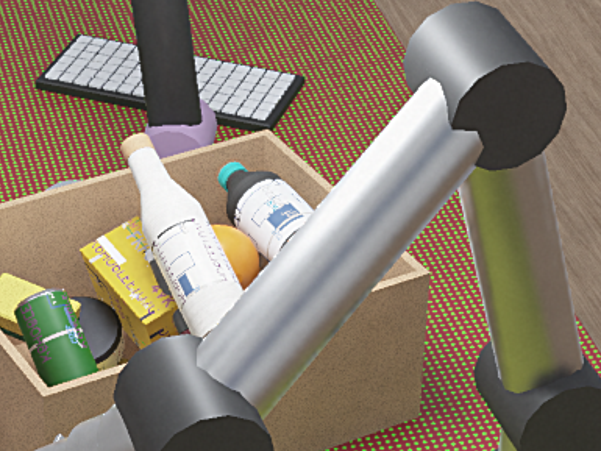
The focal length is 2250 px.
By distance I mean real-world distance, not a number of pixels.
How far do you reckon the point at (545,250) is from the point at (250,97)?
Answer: 0.87 m
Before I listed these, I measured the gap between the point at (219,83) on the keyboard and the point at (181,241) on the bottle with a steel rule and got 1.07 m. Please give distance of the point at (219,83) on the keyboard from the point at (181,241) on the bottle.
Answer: 1.07 m
